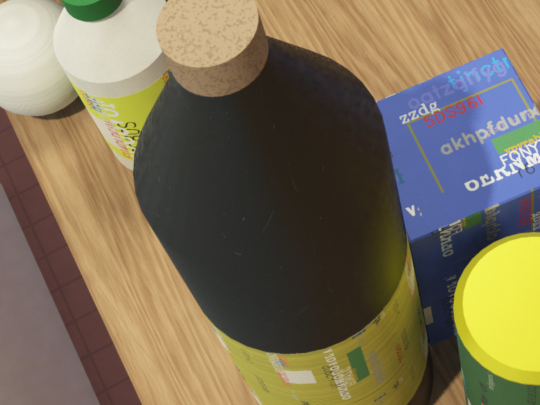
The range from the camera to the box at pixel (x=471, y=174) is 53.7 cm.
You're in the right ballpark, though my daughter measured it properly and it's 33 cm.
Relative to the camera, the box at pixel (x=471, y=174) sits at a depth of 33 cm.
